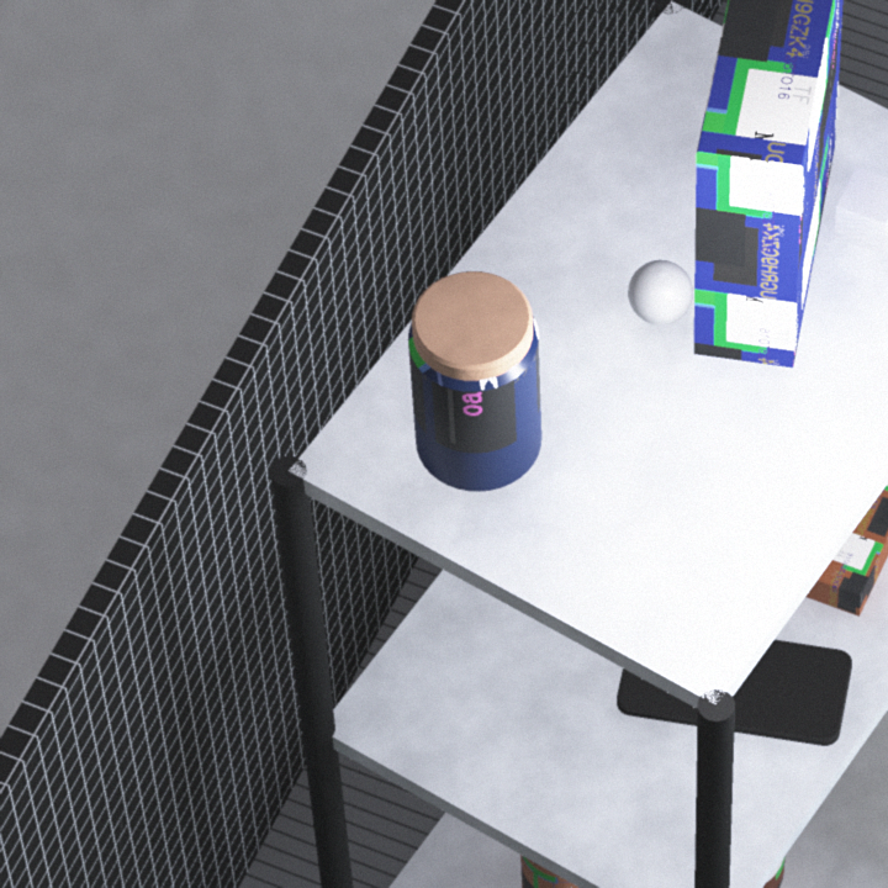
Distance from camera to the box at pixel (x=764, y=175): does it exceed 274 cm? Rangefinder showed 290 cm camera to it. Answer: Yep.
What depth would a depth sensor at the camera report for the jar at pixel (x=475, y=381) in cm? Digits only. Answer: 291
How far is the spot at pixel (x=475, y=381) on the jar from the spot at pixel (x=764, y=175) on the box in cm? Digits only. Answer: 22
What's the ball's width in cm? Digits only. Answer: 4
